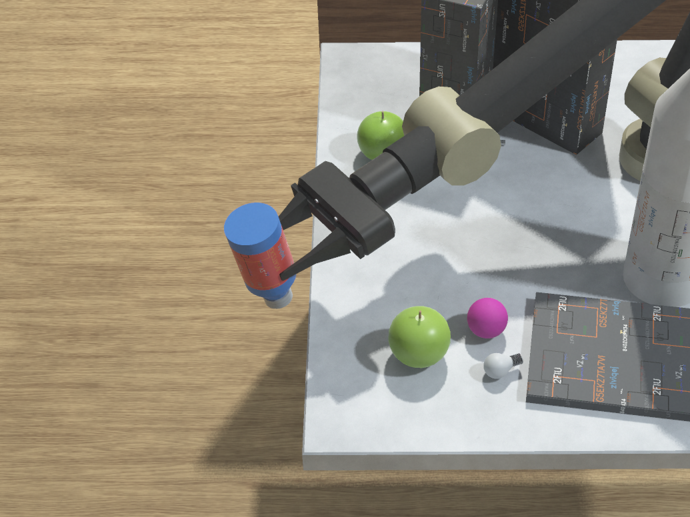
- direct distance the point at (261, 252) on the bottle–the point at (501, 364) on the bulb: 0.9 feet
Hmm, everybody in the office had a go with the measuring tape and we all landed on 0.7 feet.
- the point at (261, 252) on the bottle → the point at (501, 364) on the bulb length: 0.7 feet
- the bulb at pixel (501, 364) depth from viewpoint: 3.4 feet
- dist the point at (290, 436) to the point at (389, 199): 2.2 feet
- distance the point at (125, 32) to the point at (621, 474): 3.9 feet
